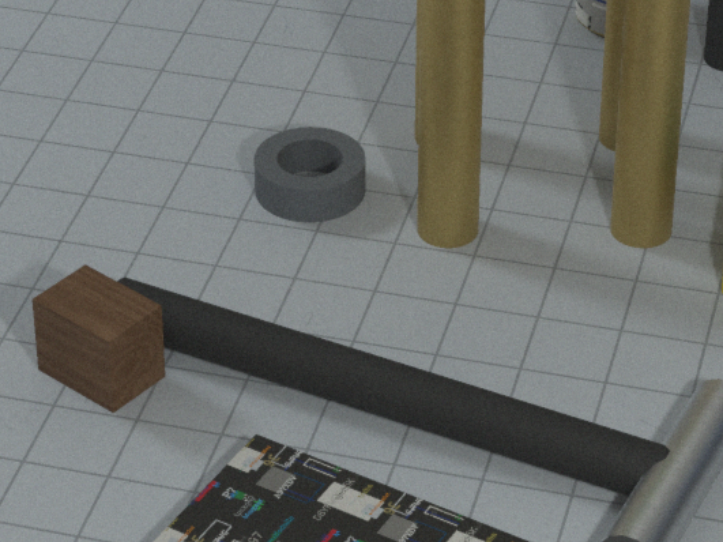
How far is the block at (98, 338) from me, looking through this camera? 46.4 inches.
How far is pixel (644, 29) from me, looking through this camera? 48.2 inches.
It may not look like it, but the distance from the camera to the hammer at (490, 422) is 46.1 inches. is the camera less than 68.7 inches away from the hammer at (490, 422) Yes.
